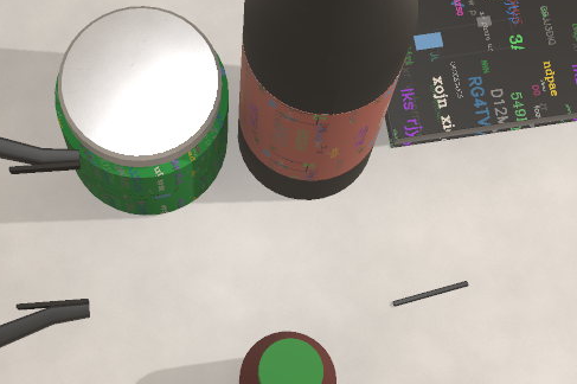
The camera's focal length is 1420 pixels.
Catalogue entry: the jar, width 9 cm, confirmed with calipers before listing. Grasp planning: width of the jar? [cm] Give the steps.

True size ≈ 9.0 cm (from the question)
Answer: 9.0 cm
